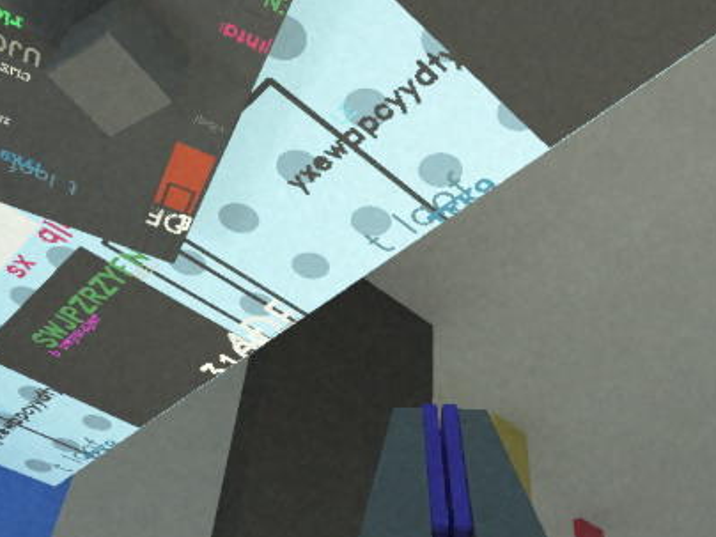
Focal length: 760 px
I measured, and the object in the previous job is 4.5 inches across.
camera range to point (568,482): 91.6 inches.
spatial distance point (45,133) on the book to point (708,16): 10.9 inches.
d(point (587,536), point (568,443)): 19.7 inches.
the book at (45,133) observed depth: 13.1 inches.
